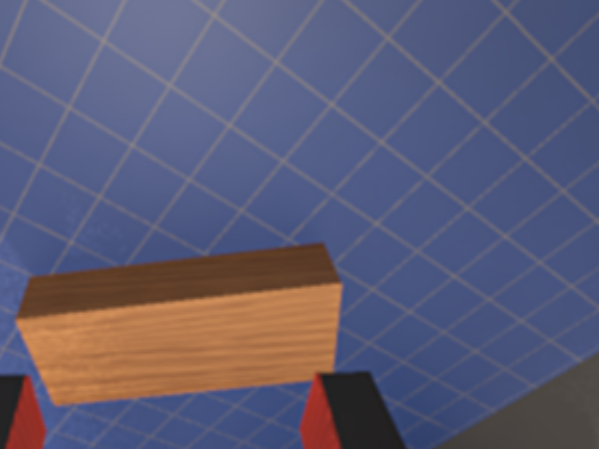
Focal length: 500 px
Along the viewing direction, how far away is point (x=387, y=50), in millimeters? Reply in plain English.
Looks like 107 millimetres.
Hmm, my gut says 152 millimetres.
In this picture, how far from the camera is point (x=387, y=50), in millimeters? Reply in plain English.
107 millimetres or so.
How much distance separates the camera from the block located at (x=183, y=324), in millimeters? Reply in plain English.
I'd estimate 111 millimetres.
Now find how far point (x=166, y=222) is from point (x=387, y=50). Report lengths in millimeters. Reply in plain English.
I get 57 millimetres.
